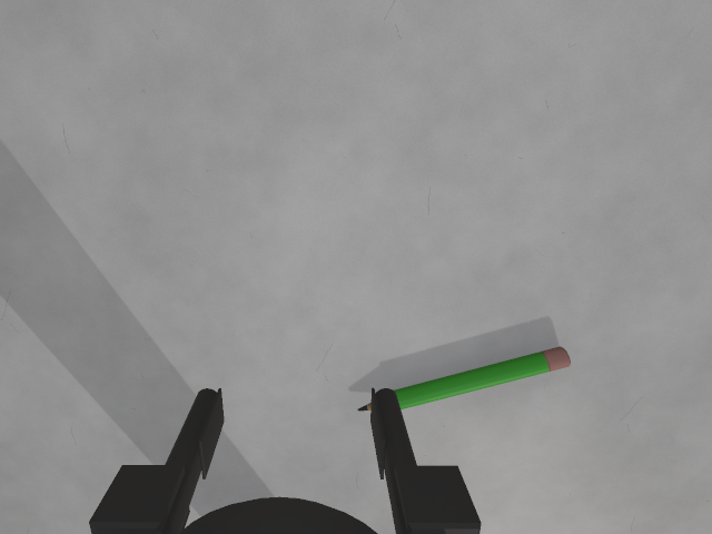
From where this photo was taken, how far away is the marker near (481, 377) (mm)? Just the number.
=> 275
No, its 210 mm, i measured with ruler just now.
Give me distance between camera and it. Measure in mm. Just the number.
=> 210
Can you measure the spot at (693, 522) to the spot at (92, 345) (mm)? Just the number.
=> 348
